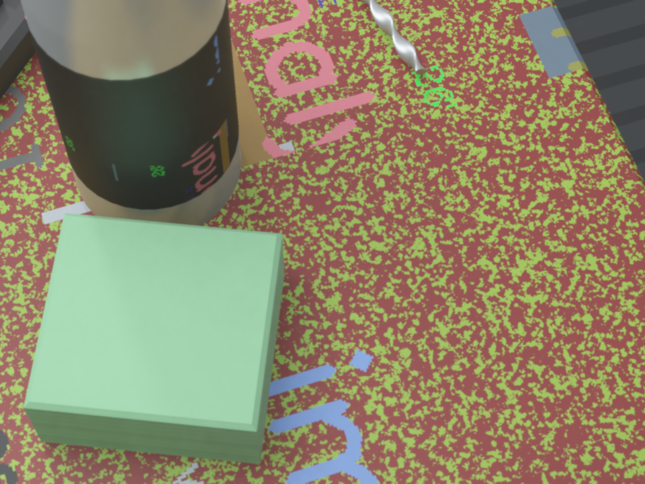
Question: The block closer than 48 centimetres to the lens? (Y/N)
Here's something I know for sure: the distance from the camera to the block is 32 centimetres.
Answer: Y.

